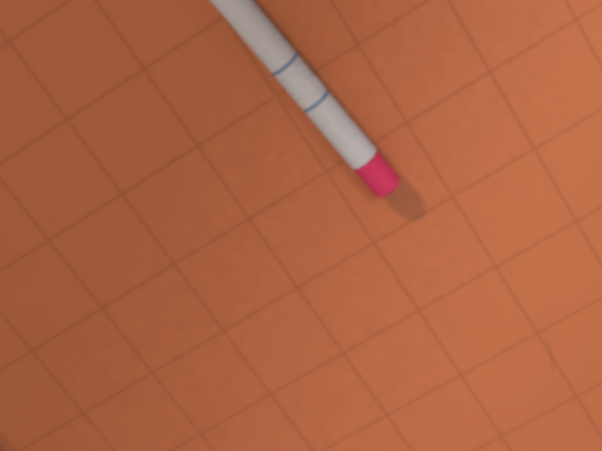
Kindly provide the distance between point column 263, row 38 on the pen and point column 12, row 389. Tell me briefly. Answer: About 15.2 cm apart.
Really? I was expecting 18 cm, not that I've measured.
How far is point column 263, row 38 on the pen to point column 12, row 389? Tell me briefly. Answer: 15.2 cm
